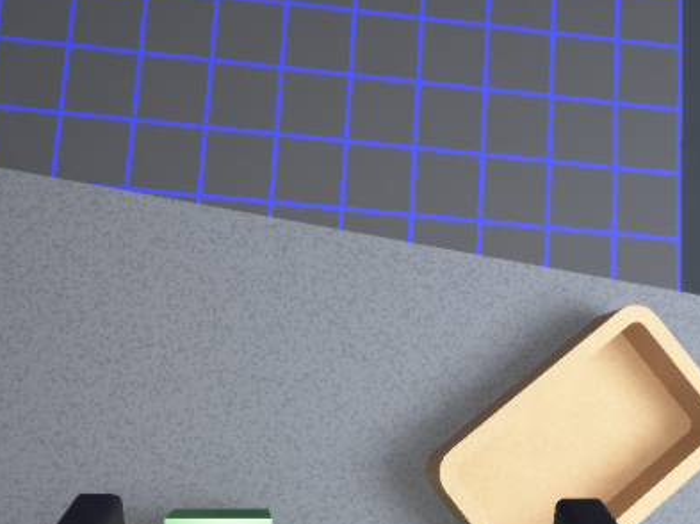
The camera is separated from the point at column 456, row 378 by 13.2 inches.
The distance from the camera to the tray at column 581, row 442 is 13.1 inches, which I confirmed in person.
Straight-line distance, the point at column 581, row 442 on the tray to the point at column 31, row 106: 10.5 inches.
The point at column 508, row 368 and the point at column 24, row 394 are 7.7 inches apart.
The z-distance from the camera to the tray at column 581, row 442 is 13.1 inches.
